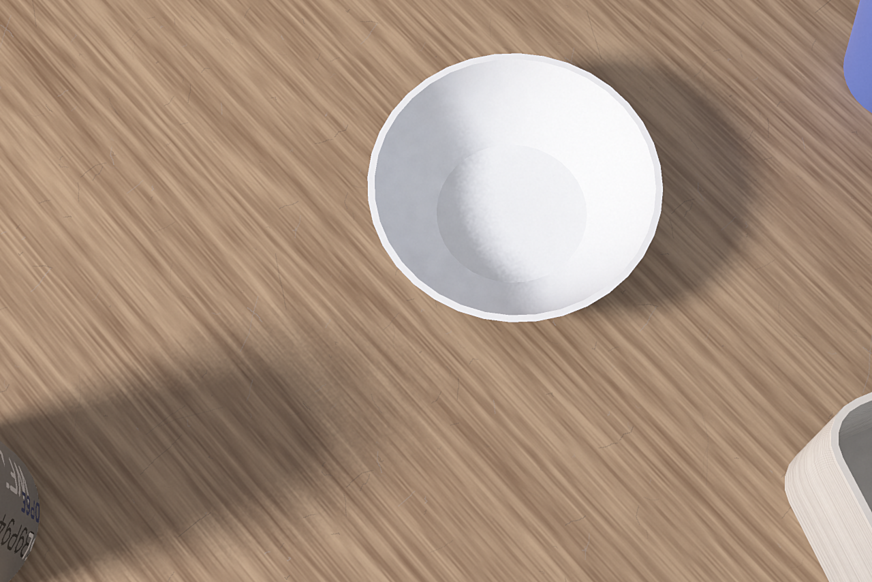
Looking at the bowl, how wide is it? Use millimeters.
126 mm

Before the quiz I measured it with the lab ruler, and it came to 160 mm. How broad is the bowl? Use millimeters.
160 mm

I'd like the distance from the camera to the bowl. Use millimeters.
802 mm

